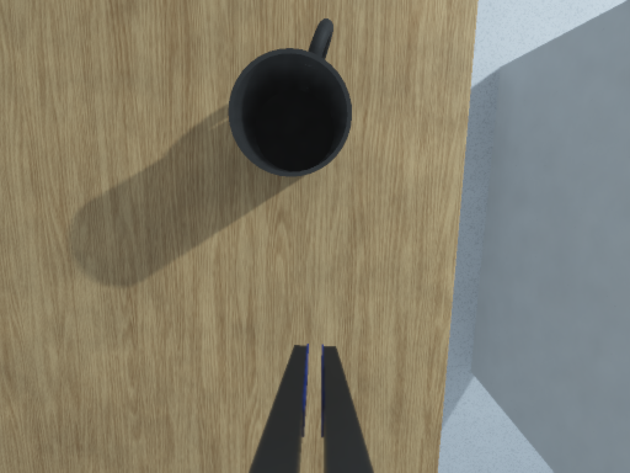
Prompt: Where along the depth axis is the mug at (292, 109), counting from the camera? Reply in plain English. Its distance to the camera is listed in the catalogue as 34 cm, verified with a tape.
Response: The answer is 34 cm.

